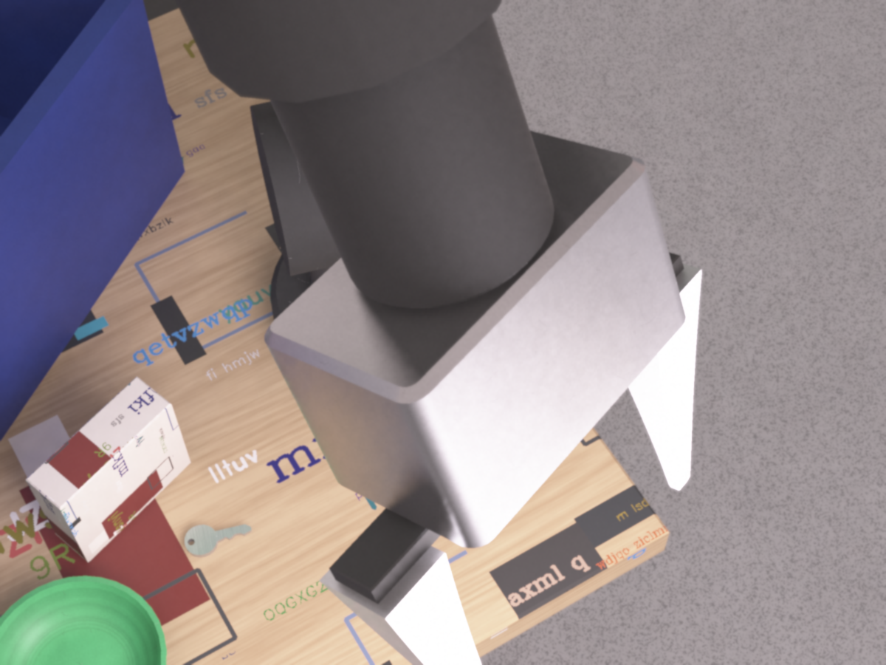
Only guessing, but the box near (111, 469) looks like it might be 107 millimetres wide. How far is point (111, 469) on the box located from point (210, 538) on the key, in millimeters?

roughly 79 millimetres

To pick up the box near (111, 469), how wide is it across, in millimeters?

roughly 94 millimetres

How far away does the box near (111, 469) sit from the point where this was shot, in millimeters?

roughly 827 millimetres

